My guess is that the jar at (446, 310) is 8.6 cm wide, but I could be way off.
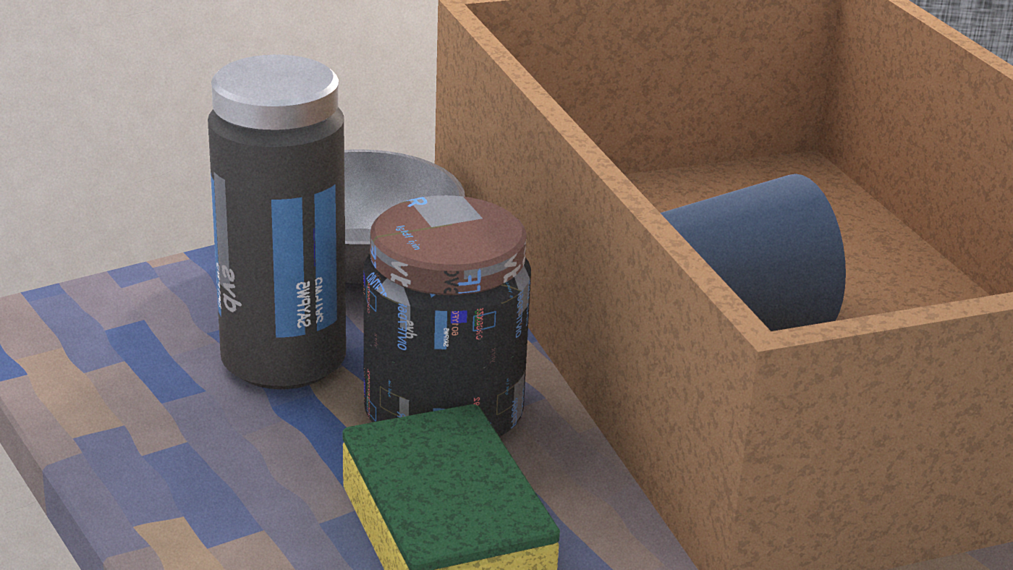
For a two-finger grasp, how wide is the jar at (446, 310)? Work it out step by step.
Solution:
Distance ~ 72.6 cm
Edge pixels: (364, 310), (528, 319)
Span in pixels = sqrt((528 - 364)**2 + (319 - 310)**2) = 164 px
Focal length ~ 1650 px
Actual span = distance * span in pixels / focal length = 72.6 * 164 / 1650 = 7.2 cm
